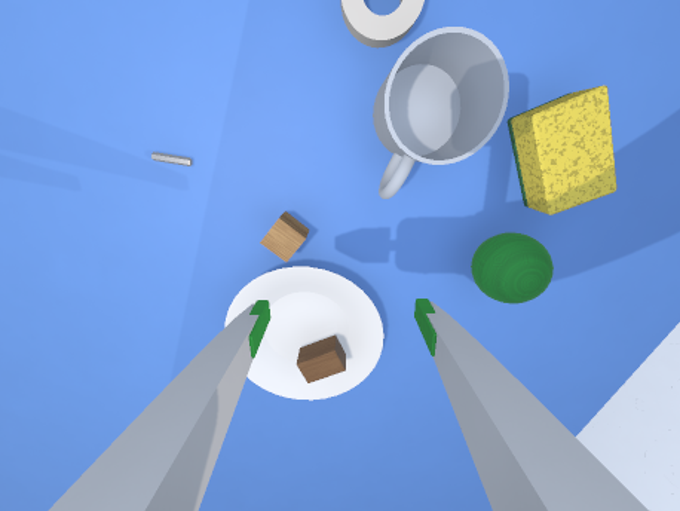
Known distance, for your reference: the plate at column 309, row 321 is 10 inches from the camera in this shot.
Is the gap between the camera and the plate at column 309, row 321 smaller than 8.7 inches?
No
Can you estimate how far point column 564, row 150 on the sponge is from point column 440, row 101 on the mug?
3.2 inches
